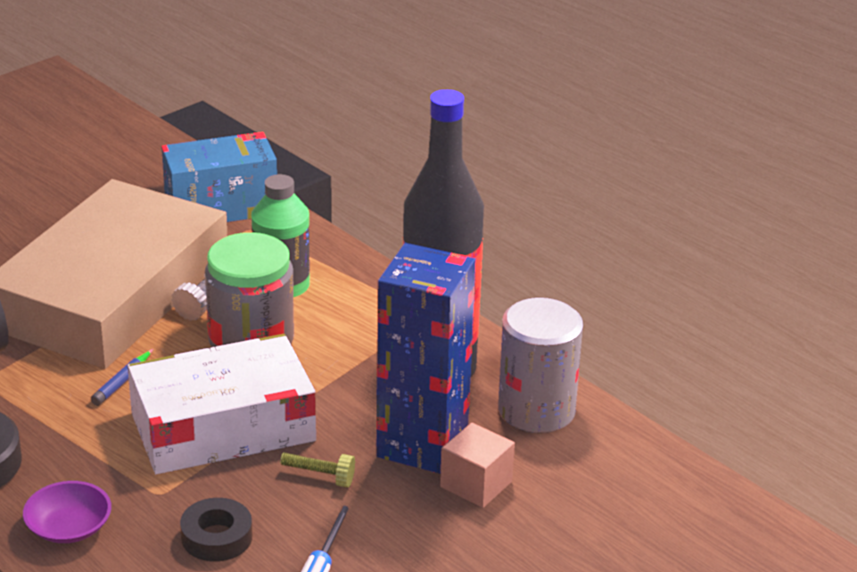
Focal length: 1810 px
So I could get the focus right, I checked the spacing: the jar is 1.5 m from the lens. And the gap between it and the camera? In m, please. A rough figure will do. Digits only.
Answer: 1.5
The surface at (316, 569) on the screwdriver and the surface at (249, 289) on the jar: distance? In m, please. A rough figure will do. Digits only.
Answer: 0.3
